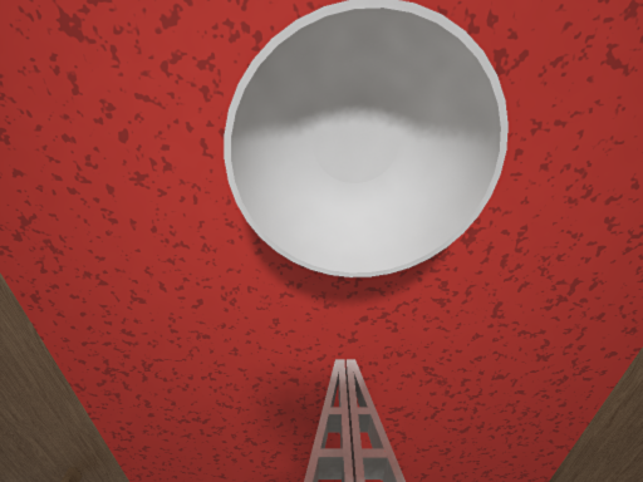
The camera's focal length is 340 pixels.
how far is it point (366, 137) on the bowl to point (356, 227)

around 5.3 cm

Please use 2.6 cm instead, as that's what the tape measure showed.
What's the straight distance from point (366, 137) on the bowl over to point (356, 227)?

2.6 cm

